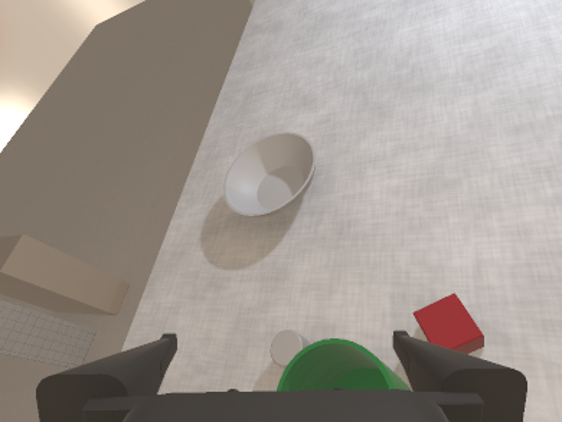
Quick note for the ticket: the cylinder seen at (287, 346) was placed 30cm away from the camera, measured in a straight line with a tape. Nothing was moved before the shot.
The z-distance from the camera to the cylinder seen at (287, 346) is 30cm.
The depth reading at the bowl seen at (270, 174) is 45.6cm.
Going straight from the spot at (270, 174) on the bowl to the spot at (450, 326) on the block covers 28.3cm.
